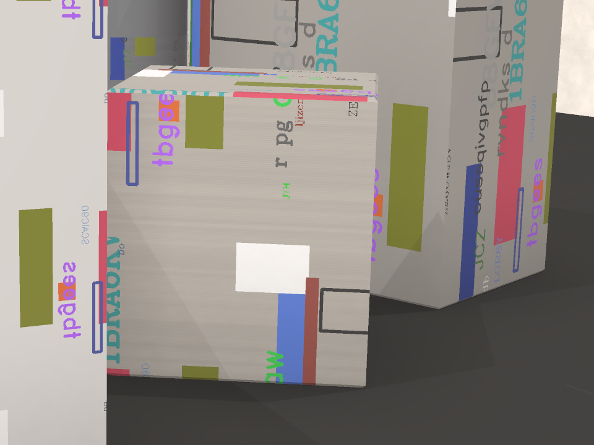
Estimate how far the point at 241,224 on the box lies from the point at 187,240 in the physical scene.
About 14 millimetres
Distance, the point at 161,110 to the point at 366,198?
About 54 millimetres
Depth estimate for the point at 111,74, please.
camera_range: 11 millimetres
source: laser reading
It looks closer to 446 millimetres, so I'd double-check that 11 millimetres.
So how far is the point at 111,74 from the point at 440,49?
About 111 millimetres
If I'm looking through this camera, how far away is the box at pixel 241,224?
About 334 millimetres
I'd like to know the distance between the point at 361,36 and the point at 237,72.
About 55 millimetres
